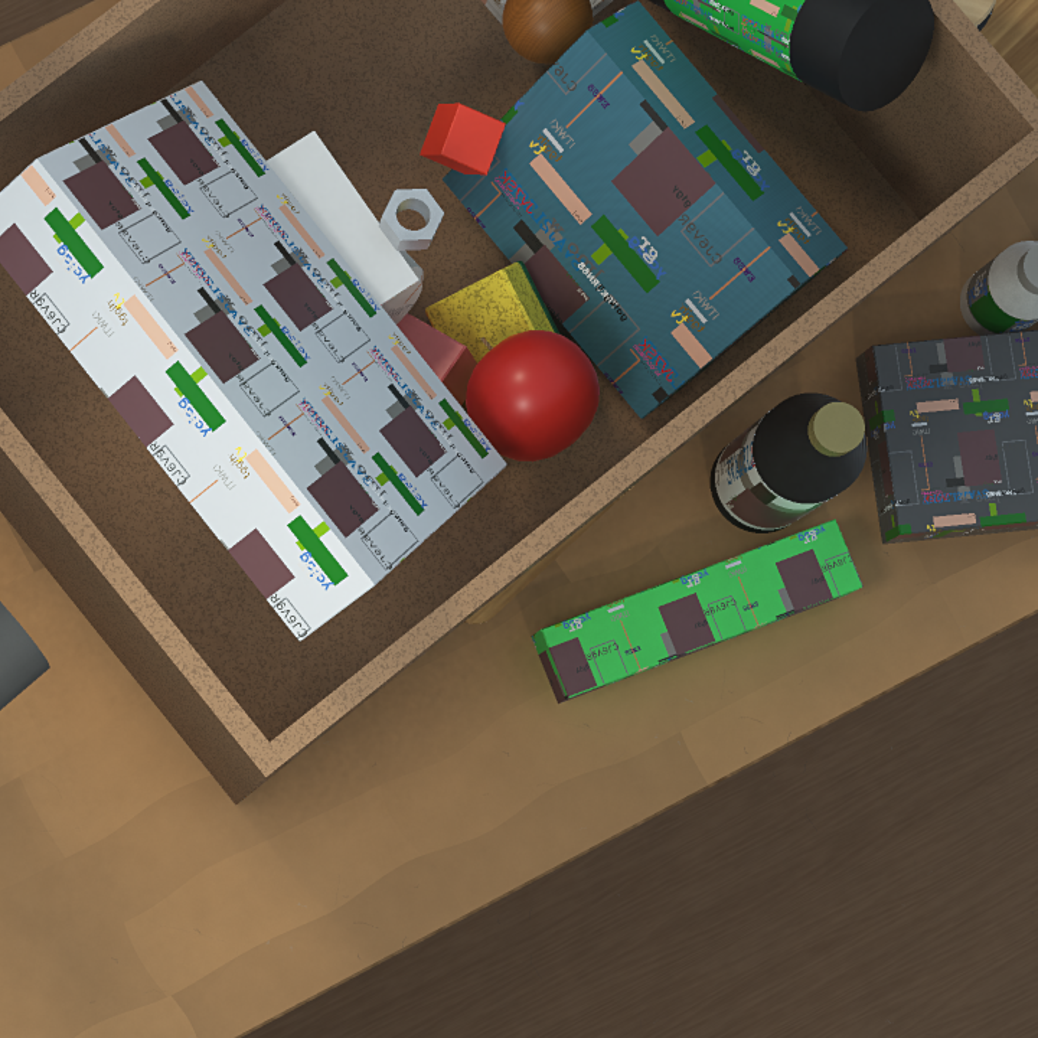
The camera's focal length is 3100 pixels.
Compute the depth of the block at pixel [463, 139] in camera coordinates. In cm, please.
The camera is 191 centimeters from the block at pixel [463, 139].
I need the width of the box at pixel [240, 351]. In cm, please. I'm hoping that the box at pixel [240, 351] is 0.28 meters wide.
Close to 29 centimeters.
